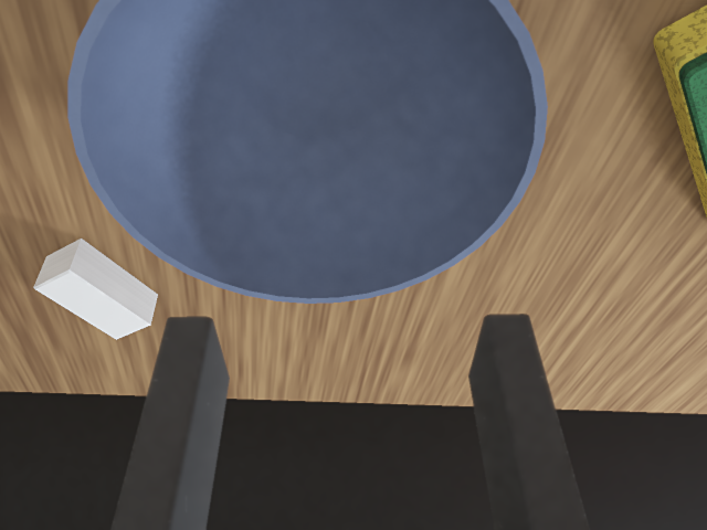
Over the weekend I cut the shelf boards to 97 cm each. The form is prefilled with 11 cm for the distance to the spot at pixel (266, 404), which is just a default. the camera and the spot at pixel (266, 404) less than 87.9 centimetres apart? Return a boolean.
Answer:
True
